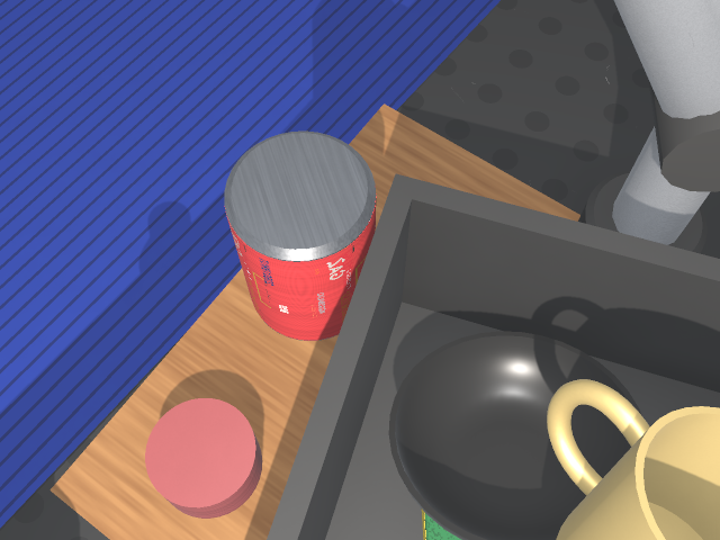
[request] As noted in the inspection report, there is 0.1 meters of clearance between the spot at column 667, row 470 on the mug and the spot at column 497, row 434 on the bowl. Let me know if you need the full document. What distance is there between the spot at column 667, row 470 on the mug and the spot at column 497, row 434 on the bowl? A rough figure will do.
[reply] 0.1 meters.
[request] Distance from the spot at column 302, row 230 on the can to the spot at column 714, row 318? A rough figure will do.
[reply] About 0.2 meters.
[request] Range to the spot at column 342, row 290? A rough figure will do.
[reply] About 0.43 meters.
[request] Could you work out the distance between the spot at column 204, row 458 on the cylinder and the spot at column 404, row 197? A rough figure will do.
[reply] About 0.17 meters.
